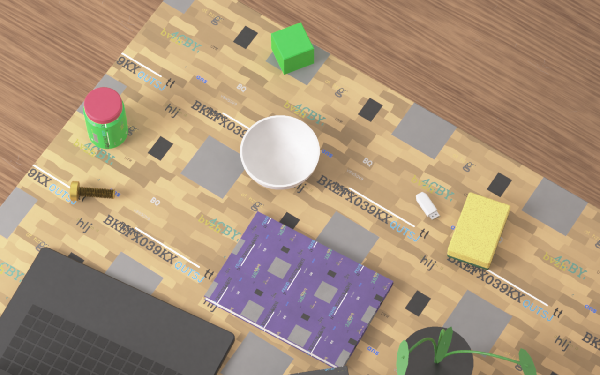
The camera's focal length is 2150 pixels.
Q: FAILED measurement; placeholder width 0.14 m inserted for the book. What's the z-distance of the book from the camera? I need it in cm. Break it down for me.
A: Real size ~ 16.4 cm
Edge pixels: (274, 336), (322, 244)
Size in pixels = sqrt((322 - 274)**2 + (336 - 244)**2) = 104 px
Distance from the camera = focal length * real size / size in pixels = 2150 * 16.4 / 104 = 339.0 cm
